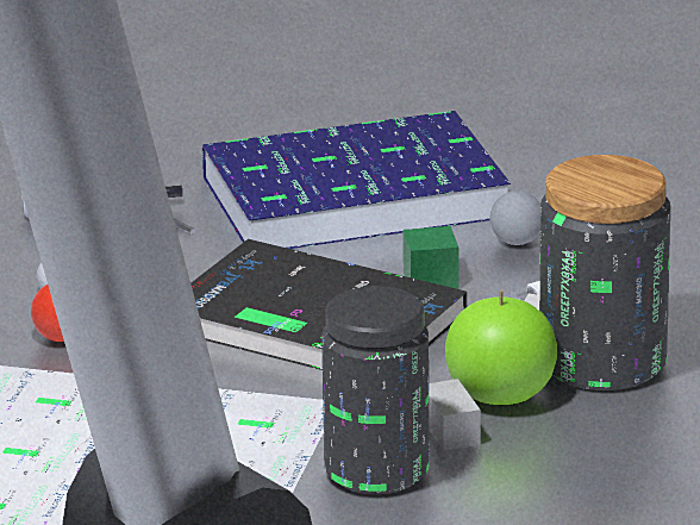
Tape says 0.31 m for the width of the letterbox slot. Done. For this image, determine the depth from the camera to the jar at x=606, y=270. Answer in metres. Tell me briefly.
Depth: 2.66 m.

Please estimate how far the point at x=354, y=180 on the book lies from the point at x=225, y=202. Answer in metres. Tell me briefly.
Around 0.1 m.

